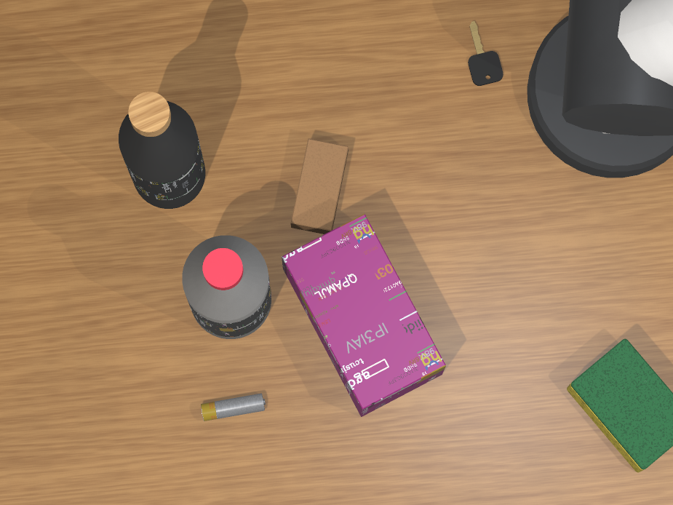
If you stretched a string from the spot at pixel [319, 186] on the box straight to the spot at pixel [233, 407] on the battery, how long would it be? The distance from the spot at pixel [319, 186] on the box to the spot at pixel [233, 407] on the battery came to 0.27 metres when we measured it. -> 0.27 metres.
